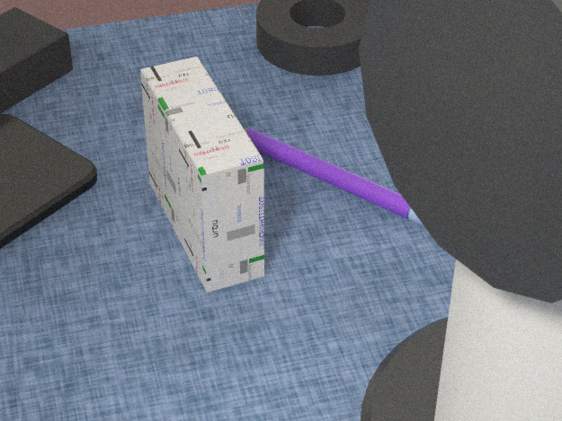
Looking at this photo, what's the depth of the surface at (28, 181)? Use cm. 60.4 cm
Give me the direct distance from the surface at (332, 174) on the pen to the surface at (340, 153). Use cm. 2.9 cm
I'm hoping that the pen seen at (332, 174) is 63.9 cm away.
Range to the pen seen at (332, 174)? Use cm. 60.9 cm
